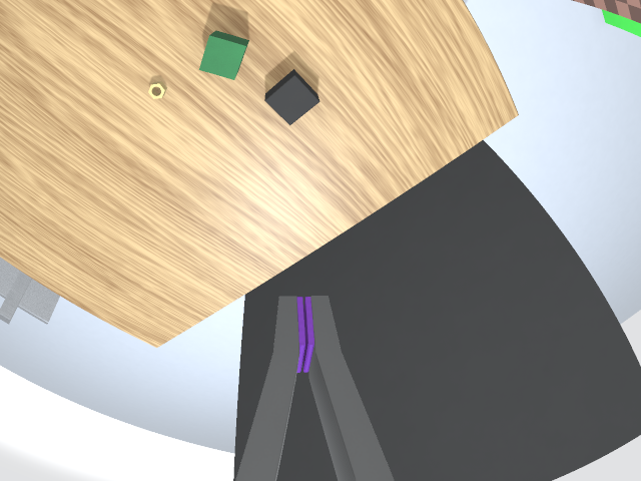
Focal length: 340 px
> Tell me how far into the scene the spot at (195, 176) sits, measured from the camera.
37.1 cm
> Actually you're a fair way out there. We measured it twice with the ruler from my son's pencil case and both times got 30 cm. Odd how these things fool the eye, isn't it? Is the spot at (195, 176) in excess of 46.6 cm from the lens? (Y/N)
N
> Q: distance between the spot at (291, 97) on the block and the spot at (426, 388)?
37.7 cm
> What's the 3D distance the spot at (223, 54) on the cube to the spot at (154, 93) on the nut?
7.6 cm
